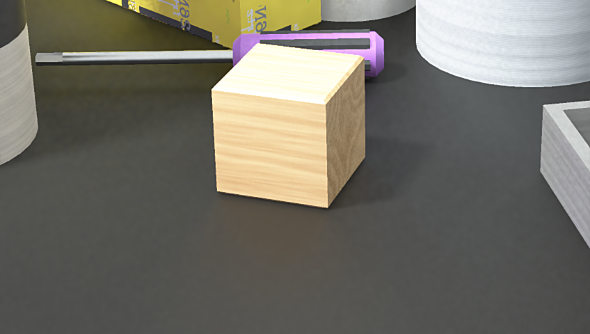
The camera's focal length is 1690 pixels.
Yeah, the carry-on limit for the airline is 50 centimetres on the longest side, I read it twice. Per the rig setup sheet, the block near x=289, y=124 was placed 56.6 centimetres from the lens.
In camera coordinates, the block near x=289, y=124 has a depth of 56.6 centimetres.
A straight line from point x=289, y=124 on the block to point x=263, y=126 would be 1 centimetre long.
